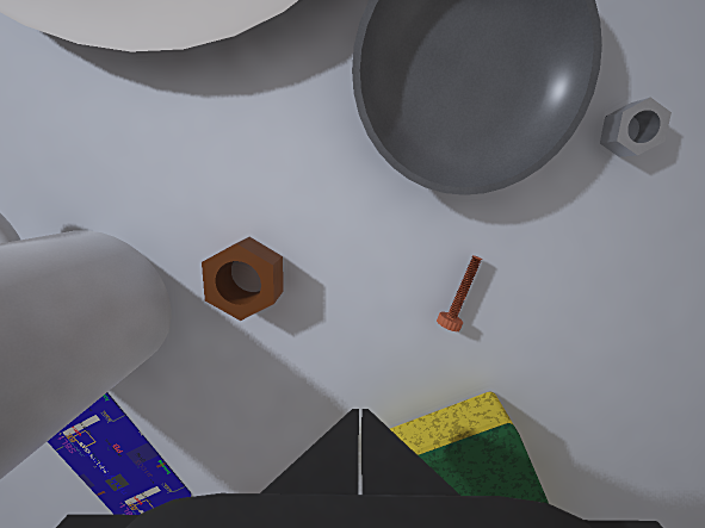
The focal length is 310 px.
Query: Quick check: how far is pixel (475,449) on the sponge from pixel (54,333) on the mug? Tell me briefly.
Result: That's roughly 17.3 centimeters.
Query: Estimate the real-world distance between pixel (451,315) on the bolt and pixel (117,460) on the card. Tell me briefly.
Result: Straight line: 21.5 centimeters.
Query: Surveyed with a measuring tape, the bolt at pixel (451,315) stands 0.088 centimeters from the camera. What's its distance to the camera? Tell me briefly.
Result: About 15.3 centimeters, going by the photo. Is 0.088 centimeters a typo?
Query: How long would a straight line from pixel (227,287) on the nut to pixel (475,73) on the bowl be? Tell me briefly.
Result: 14.6 centimeters
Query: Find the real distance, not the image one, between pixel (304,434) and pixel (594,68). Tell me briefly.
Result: It's about 21.9 centimeters.
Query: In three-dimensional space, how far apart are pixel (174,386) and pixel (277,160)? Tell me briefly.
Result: ~13.8 centimeters
